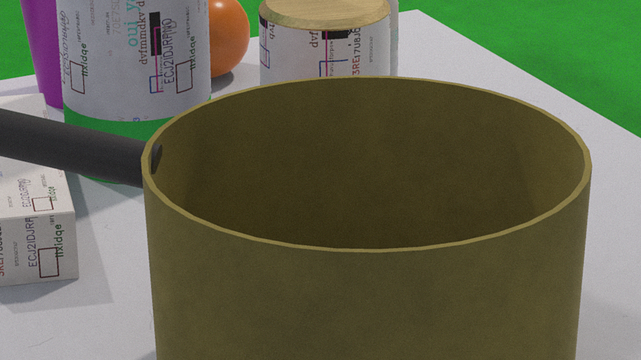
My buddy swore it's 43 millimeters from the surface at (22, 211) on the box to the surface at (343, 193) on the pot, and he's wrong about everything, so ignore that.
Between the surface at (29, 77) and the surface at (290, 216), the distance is 368 millimeters.
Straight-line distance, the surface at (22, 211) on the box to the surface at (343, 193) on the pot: 166 millimeters.
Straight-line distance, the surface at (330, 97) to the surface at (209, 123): 67 millimeters.
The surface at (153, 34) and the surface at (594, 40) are 2817 millimeters apart.
